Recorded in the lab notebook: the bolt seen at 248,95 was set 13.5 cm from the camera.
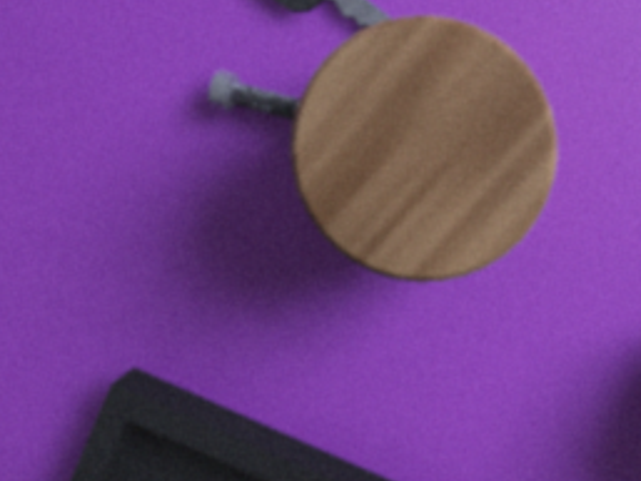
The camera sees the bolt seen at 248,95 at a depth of 13.5 cm.
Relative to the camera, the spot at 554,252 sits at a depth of 13.3 cm.
